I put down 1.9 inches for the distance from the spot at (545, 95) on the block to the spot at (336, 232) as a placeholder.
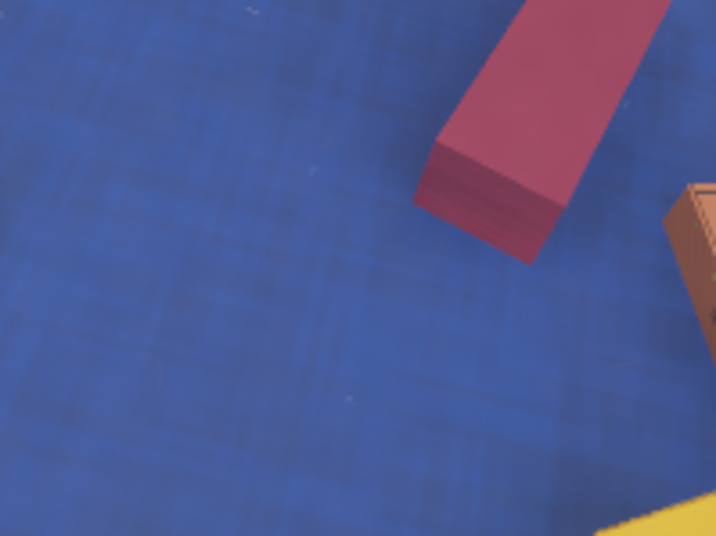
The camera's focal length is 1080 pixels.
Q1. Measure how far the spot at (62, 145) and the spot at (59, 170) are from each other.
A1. 0.3 inches.

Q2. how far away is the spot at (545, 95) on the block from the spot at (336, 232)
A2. 2.6 inches.

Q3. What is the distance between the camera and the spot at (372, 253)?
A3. 10.9 inches.

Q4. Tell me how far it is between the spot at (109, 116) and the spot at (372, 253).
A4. 3.1 inches.

